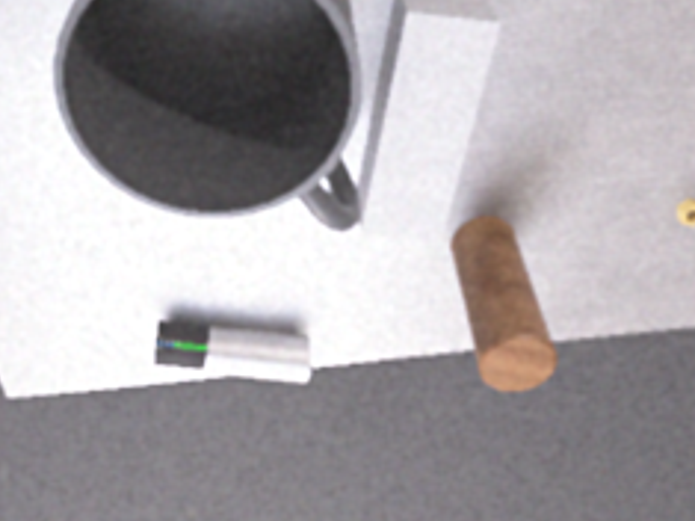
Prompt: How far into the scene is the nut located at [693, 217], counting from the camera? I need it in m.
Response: The nut located at [693, 217] is at a depth of 0.402 m.

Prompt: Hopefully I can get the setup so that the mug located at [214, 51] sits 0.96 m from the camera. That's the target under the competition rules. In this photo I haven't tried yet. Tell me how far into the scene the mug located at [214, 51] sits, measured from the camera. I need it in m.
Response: The depth of the mug located at [214, 51] is 0.341 m.

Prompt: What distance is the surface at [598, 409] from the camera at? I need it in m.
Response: The depth of the surface at [598, 409] is 0.475 m.

